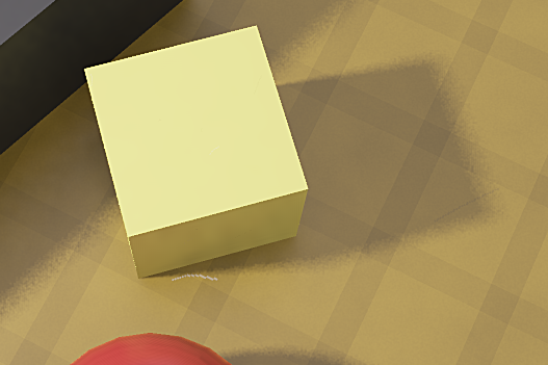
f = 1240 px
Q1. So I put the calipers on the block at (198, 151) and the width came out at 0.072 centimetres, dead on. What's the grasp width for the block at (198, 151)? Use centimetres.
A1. I think there's been a mix-up: it looks like 5.7 centimetres, not 0.072 centimetres.

